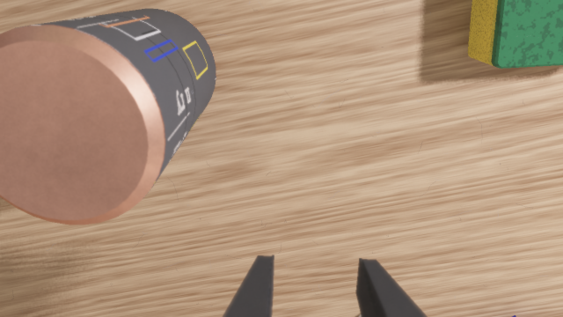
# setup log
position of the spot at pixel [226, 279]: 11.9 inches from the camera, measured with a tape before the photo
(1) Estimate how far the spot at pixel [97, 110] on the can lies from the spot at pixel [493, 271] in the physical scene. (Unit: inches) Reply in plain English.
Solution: In the real scene, the spot at pixel [97, 110] on the can and the spot at pixel [493, 271] are separated by 10.6 inches, point to point.
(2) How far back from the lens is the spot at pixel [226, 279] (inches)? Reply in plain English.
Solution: The camera sees the spot at pixel [226, 279] at a depth of 11.9 inches.
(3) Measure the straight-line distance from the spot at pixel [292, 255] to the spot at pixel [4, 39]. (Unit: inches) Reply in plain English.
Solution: The distance from the spot at pixel [292, 255] to the spot at pixel [4, 39] is 8.3 inches.
